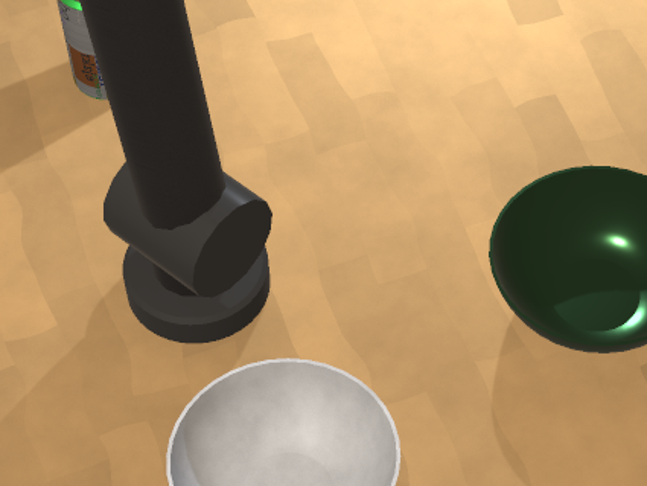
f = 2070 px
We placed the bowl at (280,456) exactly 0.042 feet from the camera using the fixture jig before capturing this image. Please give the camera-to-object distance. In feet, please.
About 5 feet, going by the photo. Is 0.042 feet a typo?
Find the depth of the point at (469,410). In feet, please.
It's roughly 5 feet from the lens.
